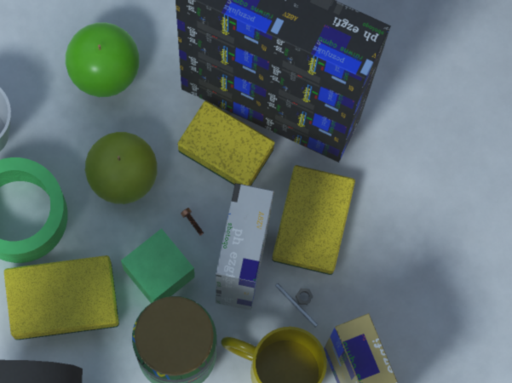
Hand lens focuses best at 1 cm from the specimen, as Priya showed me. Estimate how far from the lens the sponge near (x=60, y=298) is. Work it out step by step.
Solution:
Actual size ~ 11.2 cm
Opposite edges: (7, 304), (114, 290)
Apparent size = sqrt((114 - 7)**2 + (304 - 290)**2) = 108 px
Focal length ~ 1570 px
Distance = focal length * actual size / apparent size = 1570 * 11.2 / 108 = 162.8 cm
